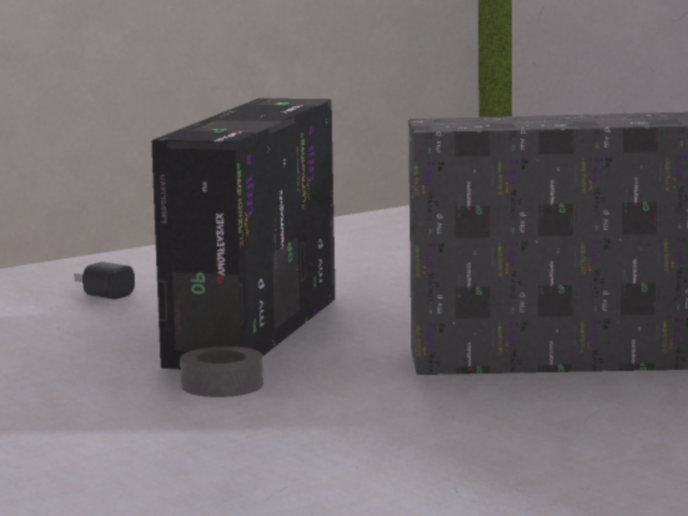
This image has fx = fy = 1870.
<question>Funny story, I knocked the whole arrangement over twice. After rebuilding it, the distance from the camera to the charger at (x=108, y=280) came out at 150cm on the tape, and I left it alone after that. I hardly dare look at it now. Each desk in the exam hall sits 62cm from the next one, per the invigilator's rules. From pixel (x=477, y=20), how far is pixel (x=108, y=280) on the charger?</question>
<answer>359.2cm</answer>
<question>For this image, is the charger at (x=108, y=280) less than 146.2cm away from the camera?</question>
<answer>no</answer>
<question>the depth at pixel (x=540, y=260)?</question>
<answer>It's 126cm away.</answer>
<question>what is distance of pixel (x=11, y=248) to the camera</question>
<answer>The depth is 413.8cm.</answer>
